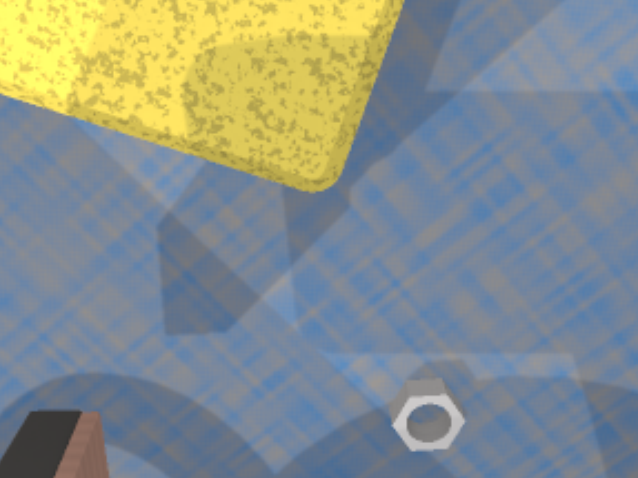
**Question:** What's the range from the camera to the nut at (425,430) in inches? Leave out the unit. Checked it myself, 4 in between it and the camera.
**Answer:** 4

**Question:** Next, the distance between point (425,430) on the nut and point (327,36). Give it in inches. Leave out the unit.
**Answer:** 2

